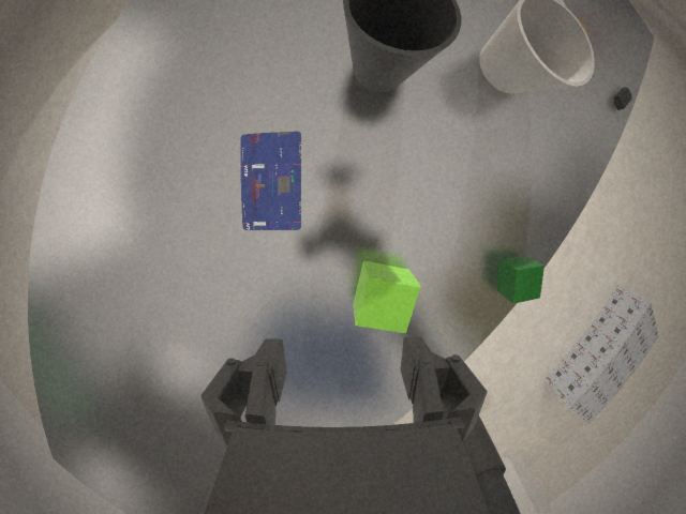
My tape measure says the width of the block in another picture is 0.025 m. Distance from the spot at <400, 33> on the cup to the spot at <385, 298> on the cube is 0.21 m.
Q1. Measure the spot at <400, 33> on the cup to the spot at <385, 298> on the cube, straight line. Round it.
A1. 0.21 m.

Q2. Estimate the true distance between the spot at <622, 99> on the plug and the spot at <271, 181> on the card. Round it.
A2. 0.43 m.

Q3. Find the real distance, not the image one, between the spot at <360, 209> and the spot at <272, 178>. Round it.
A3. 0.08 m.

